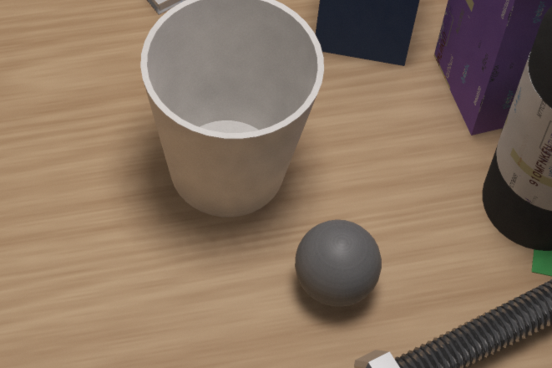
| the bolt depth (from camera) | 63 cm |
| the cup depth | 71 cm |
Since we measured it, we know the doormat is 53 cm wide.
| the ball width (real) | 4 cm |
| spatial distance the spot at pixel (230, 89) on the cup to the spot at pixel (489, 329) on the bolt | 18 cm |
